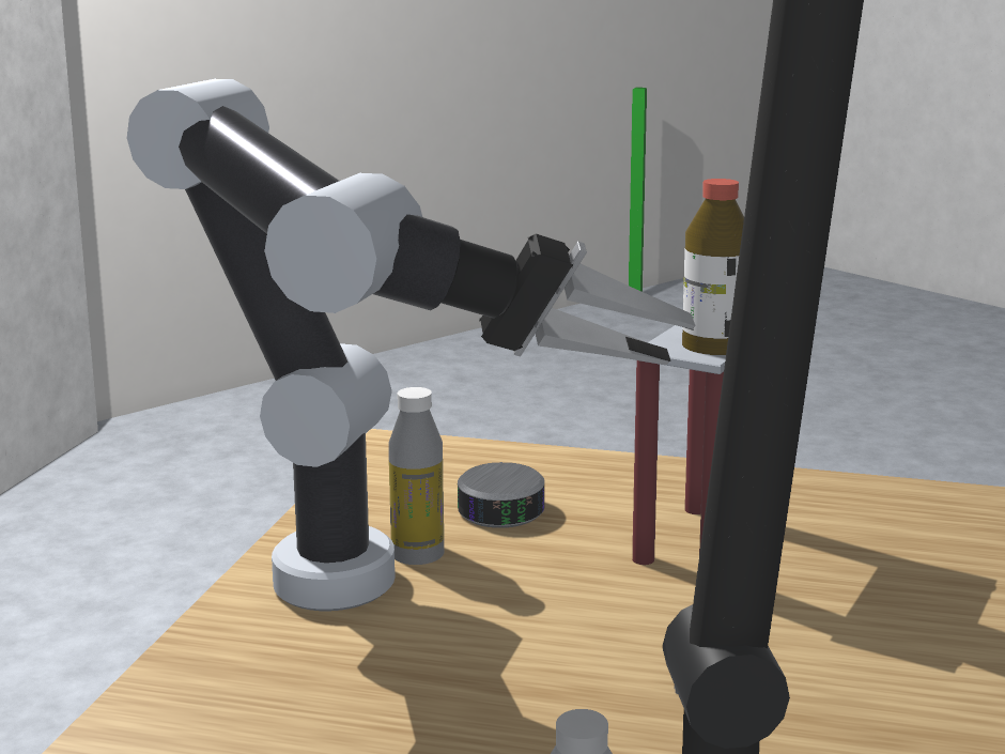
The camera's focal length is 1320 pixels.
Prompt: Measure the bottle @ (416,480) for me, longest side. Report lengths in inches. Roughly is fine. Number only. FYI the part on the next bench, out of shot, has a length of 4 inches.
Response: 6

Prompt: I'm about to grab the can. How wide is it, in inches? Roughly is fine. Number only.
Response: 3

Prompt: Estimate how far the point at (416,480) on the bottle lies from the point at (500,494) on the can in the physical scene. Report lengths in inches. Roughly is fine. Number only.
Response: 4

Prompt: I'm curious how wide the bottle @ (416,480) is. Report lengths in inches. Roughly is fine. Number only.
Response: 2

